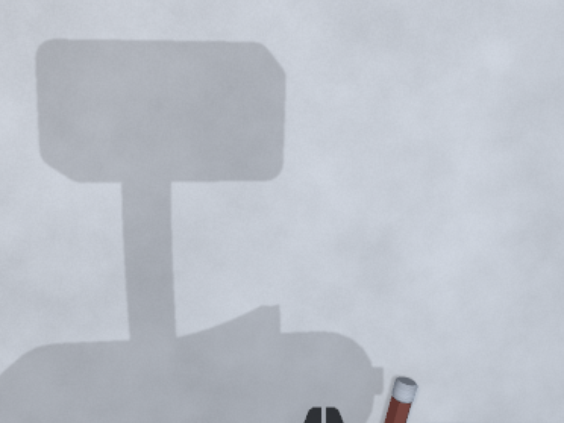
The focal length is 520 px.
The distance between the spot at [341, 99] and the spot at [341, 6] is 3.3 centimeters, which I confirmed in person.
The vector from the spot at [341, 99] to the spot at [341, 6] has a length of 3.3 centimeters.
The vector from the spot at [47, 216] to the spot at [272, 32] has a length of 10.9 centimeters.
